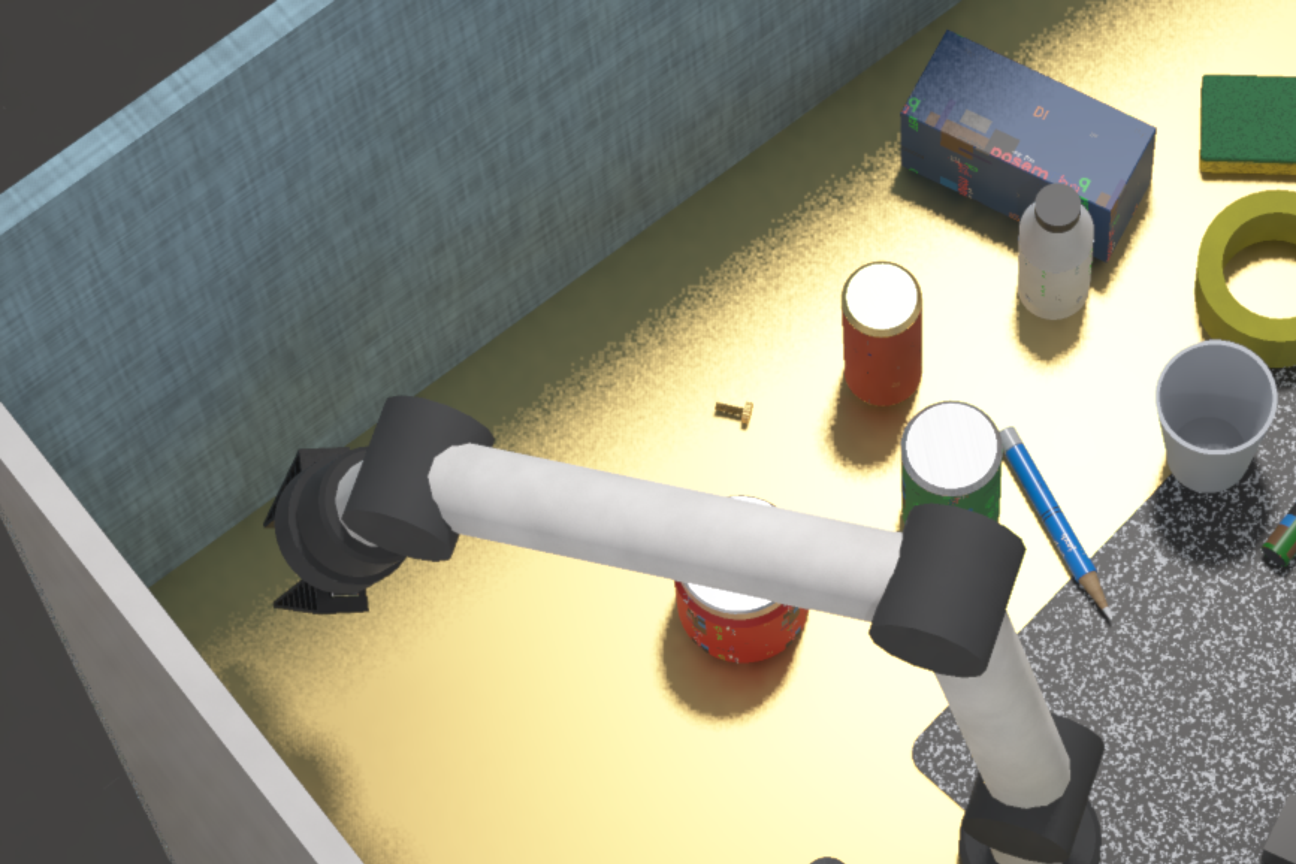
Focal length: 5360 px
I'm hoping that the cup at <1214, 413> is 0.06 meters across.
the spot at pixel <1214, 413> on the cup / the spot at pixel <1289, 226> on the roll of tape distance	0.14 meters
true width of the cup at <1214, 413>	0.08 meters
